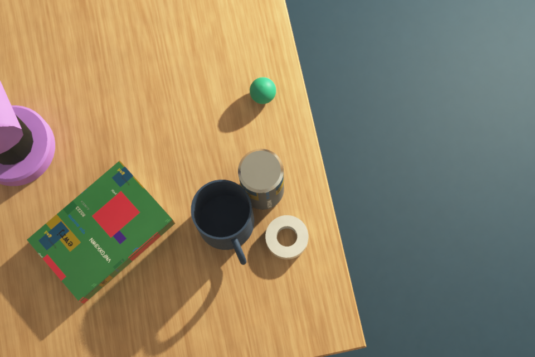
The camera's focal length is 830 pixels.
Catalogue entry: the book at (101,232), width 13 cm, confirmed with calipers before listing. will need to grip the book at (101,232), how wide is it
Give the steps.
Physical size ≈ 13.0 cm (given)
No estimate is needed, so the answer is 13.0 cm.
